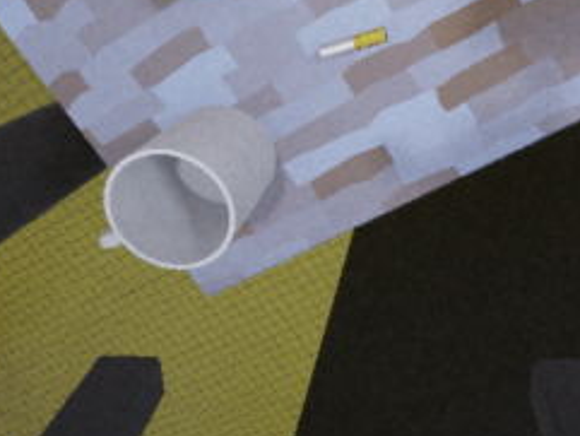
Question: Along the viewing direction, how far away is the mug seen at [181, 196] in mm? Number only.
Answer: 413

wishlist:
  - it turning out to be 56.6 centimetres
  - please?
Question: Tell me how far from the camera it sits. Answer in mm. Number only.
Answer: 413

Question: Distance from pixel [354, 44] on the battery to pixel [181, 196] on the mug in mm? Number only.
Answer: 167

